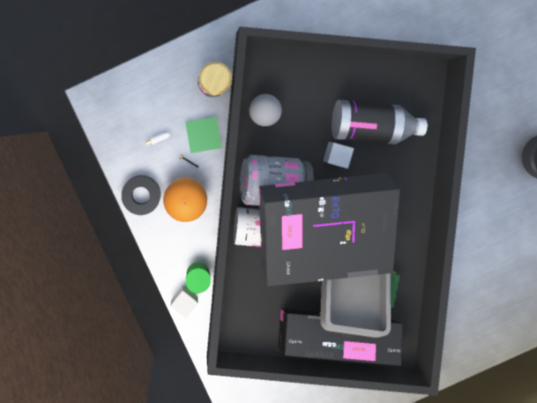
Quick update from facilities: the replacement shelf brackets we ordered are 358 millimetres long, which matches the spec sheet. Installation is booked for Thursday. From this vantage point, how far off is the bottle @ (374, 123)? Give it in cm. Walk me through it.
Real size ~ 6.7 cm
Endpoints: (377, 142), (381, 103)
Apparent size = sqrt((381 - 377)**2 + (142 - 103)**2) = 39 px
Focal length ~ 580 px
Depth = focal length * real size / apparent size = 580 * 6.7 / 39 = 99.6 cm
